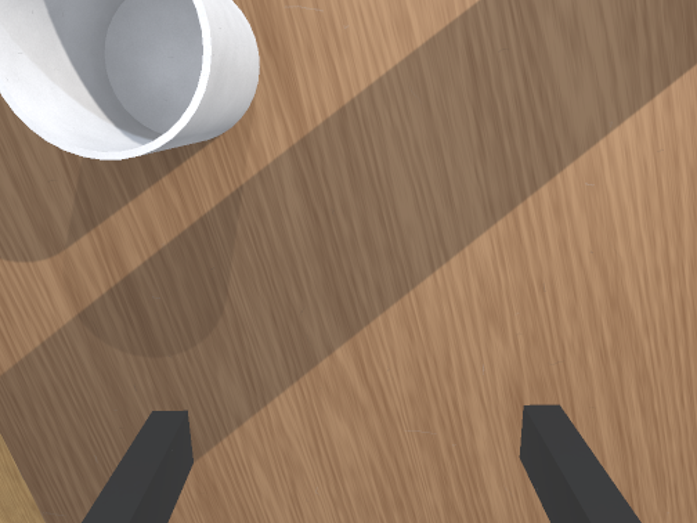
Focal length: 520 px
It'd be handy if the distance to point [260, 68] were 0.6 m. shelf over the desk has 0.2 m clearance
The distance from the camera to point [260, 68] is 0.27 m.
